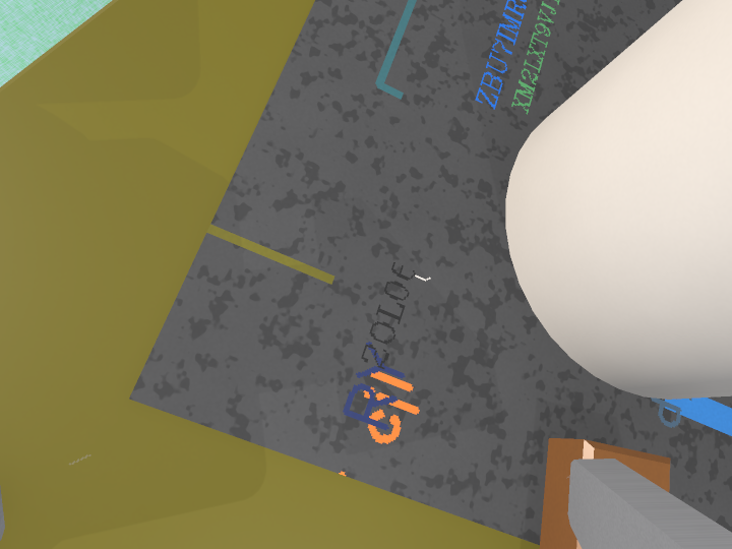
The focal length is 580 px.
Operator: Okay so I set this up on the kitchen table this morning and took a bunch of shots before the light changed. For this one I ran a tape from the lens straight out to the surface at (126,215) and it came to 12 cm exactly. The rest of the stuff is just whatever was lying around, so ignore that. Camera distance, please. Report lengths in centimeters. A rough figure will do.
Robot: 12
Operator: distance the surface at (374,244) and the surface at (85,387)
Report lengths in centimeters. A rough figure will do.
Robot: 7
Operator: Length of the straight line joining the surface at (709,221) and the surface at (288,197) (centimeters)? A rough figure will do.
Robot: 8
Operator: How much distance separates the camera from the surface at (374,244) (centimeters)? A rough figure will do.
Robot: 13
